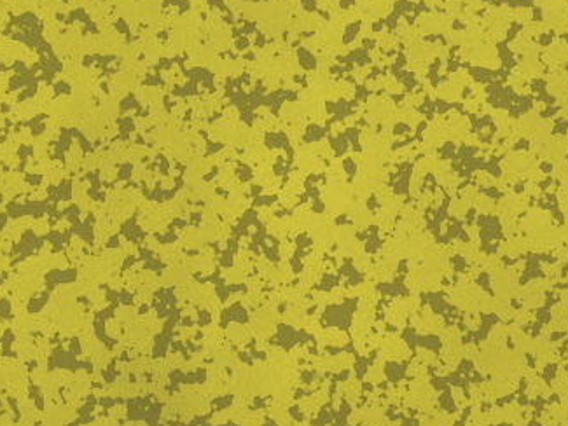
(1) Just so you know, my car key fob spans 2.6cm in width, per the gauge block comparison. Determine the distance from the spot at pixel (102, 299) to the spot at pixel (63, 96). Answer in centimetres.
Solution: 4.4cm
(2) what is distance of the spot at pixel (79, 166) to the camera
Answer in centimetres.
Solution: 17.2cm
